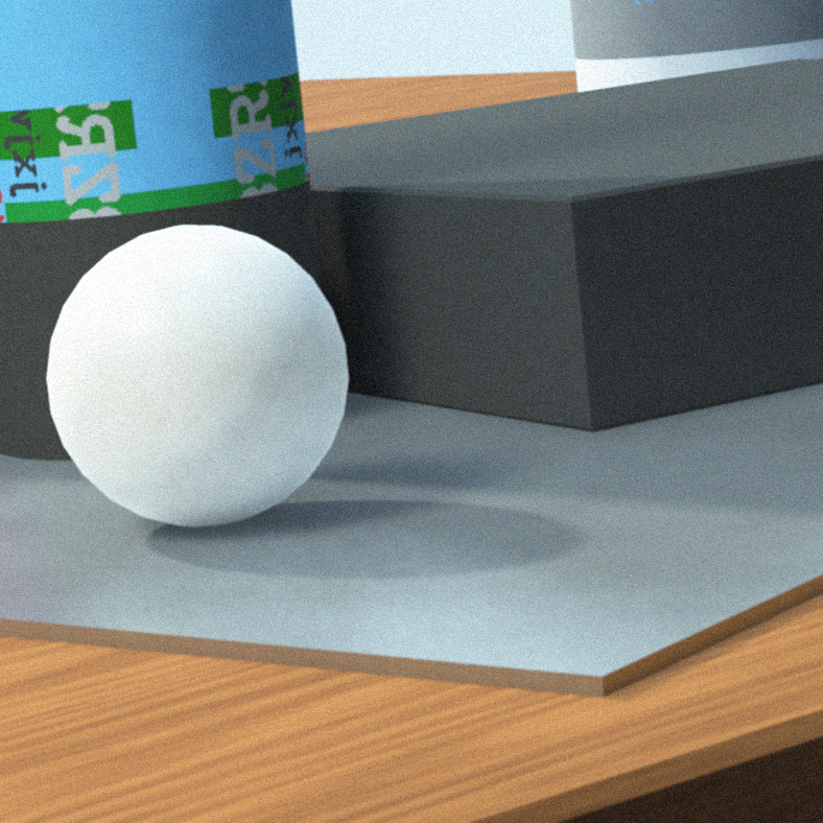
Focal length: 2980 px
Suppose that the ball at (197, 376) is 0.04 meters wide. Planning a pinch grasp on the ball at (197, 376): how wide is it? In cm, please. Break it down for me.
True span ≈ 4.0 cm (your figure)
So the width is 4.0 cm.
